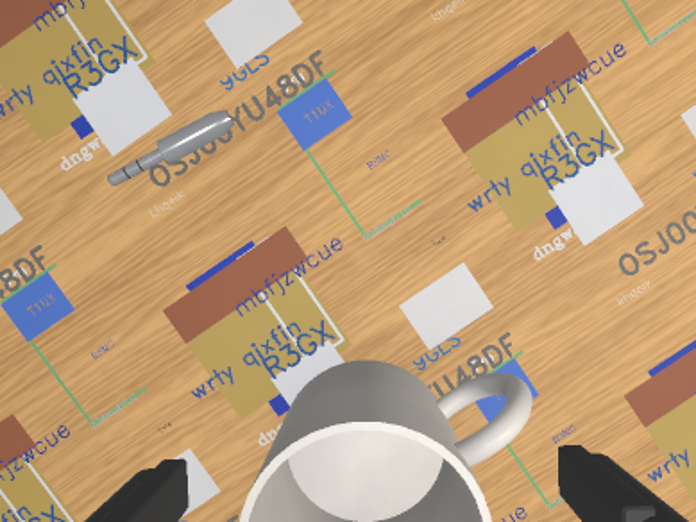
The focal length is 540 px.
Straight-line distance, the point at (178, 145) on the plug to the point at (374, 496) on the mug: 20.1 centimetres.
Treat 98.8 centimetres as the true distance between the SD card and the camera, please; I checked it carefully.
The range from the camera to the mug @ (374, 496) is 27.7 centimetres.
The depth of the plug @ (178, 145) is 26.8 centimetres.
